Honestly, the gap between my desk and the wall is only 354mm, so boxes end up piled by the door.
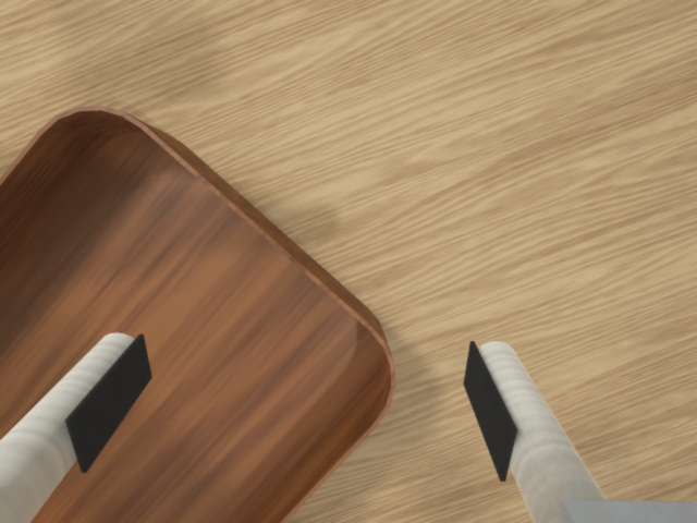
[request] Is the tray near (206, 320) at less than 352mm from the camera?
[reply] yes
